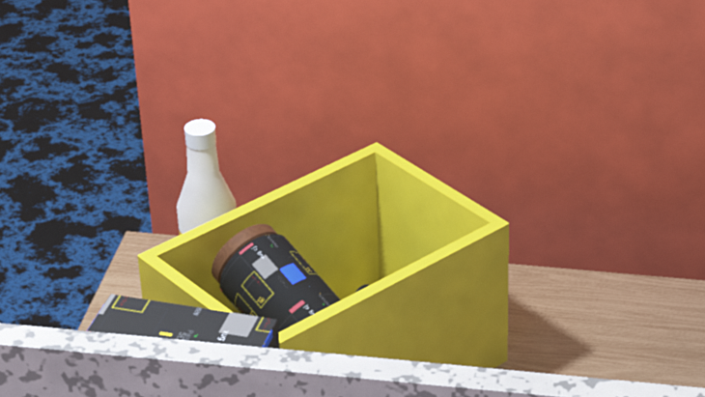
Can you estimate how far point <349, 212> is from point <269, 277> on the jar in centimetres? 22 cm
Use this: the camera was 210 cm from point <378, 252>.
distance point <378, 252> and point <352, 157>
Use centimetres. 12 cm
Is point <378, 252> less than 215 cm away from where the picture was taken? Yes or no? yes
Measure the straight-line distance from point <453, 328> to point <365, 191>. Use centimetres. 19 cm
